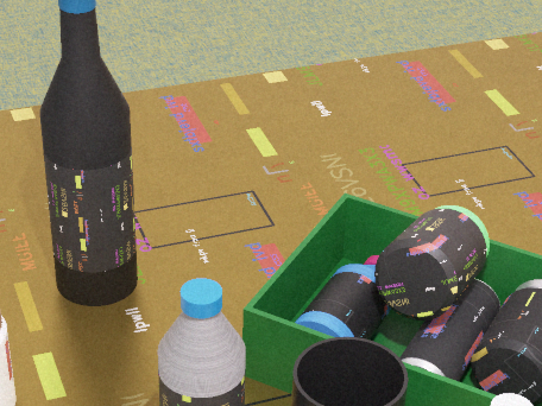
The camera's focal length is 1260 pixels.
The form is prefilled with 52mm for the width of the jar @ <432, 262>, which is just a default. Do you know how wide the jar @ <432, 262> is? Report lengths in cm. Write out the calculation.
Depth ≈ 104.7 cm
Edge pixels: (403, 231), (462, 291)
Span in pixels = √((462 - 403)² + (291 - 231)²) = 84 px
True span = depth × span in pixels / focal length = 104.7 × 84 / 1260 = 7.0 cm
